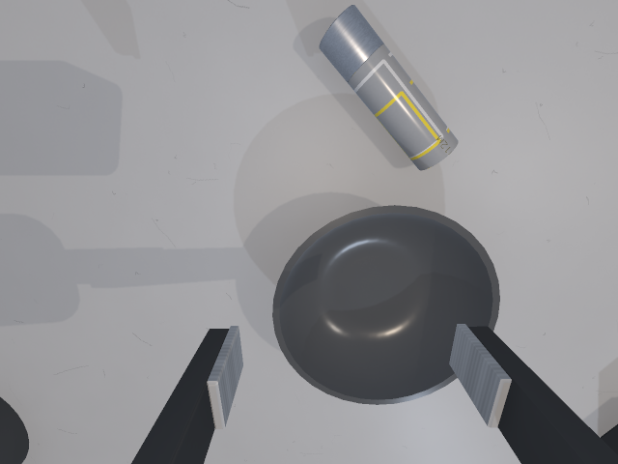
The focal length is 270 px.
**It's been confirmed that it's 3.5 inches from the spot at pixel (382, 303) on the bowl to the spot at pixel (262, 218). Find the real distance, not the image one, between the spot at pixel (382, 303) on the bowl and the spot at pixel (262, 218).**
The stated value is 3.5 inches.

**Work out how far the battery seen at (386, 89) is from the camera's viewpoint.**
The depth is 4.7 inches.

